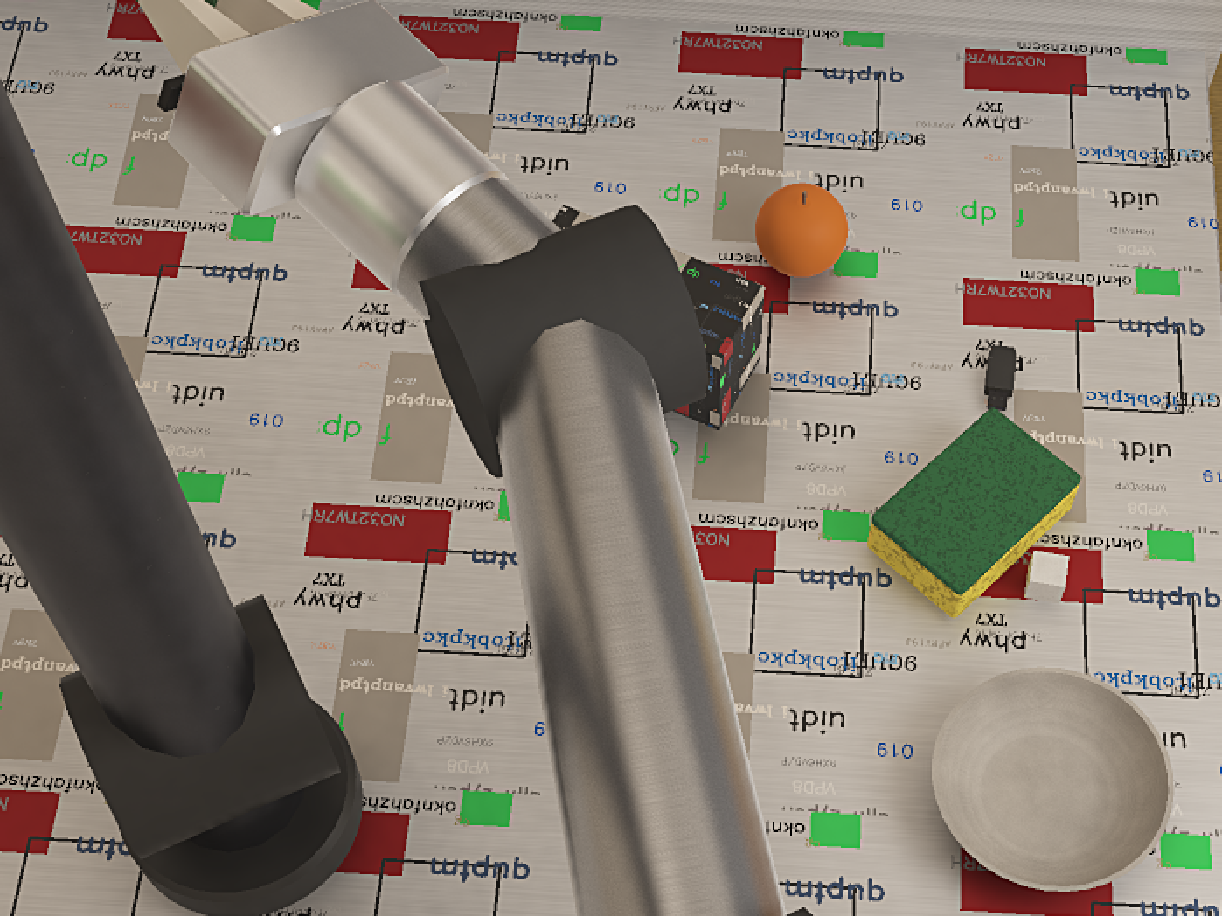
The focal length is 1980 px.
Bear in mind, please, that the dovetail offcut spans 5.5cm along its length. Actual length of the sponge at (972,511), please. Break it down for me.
Distance: about 119.2 cm
Edge pixels: (903, 576), (1041, 445)
Span in the image = sqrt((1041 - 903)^2 + (576 - 445)^2) = 190 px
Real span = distance * span in the image / focal length = 119.2 * 190 / 1980 = 11.4 cm
